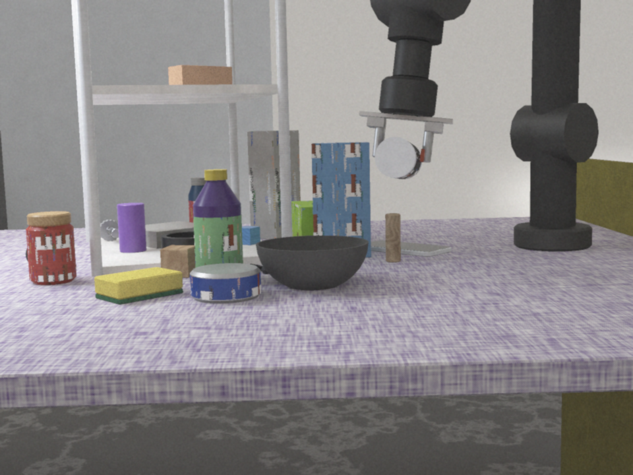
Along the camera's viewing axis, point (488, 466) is 192 cm out.
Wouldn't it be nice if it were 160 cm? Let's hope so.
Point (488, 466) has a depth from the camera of 192 cm.
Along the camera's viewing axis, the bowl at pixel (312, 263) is 96 cm out.
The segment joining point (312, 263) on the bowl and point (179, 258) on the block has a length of 24 cm.
